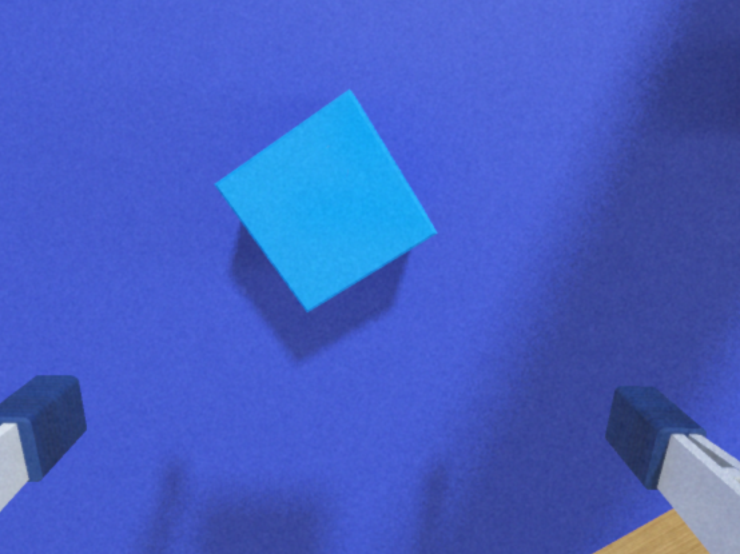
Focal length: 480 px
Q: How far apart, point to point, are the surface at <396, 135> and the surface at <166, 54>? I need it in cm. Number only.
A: 9.2
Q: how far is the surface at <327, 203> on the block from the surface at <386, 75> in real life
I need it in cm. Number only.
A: 6.7
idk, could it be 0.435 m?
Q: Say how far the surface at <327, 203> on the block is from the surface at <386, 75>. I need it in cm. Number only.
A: 6.7
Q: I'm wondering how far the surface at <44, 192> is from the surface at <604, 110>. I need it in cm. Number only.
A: 22.7
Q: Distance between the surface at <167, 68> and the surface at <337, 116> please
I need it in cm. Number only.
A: 8.7
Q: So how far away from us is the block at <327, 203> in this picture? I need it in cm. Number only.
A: 14.8
